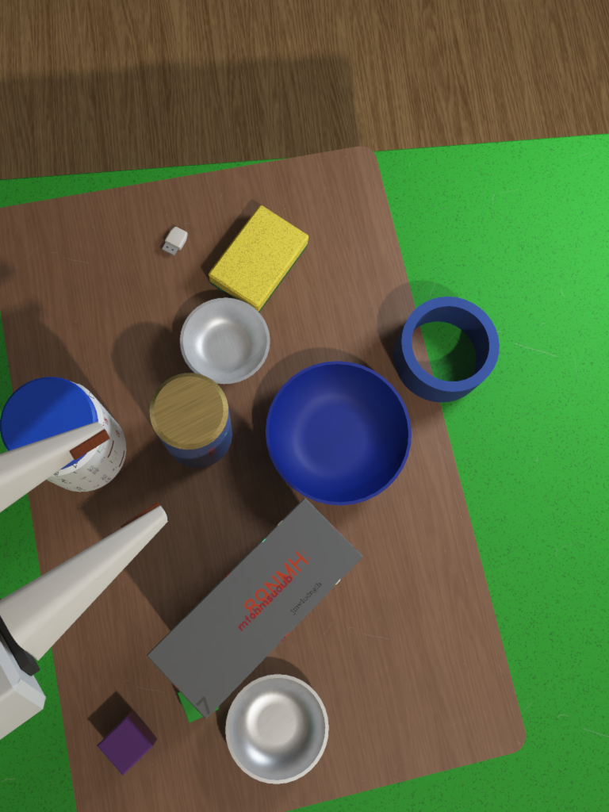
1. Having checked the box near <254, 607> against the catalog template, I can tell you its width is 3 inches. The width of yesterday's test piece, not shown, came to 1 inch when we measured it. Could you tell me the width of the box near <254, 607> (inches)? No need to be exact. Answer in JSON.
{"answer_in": 3}
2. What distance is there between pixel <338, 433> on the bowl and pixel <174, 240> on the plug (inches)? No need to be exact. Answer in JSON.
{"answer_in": 13}
